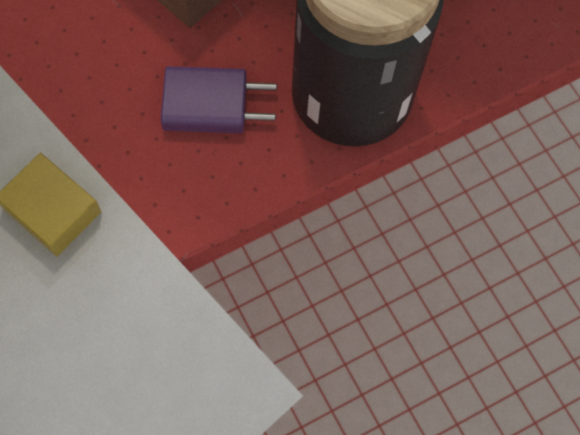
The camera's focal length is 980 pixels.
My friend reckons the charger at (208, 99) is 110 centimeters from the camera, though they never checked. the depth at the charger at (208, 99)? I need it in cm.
54.4 centimeters, roughly.
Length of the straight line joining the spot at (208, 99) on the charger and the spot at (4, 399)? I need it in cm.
Somewhere around 19.4 centimeters.
